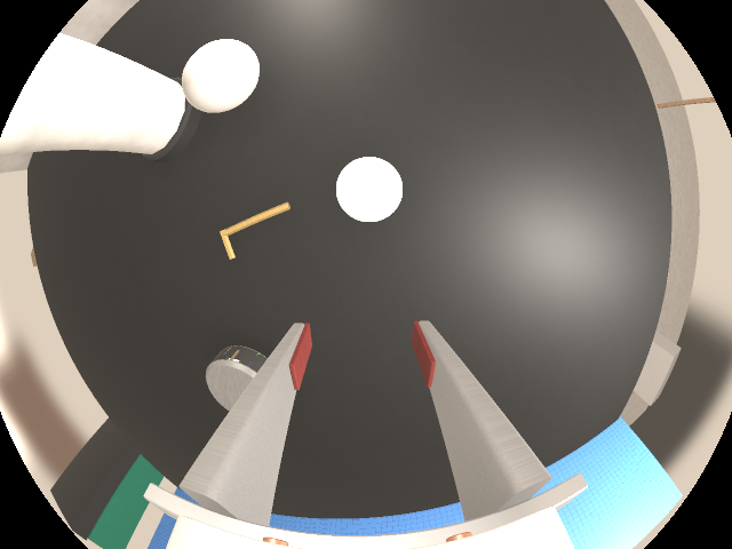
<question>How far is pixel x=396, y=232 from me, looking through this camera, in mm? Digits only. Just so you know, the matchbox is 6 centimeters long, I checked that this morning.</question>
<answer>193</answer>
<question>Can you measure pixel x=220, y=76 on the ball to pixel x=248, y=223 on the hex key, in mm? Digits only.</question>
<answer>123</answer>
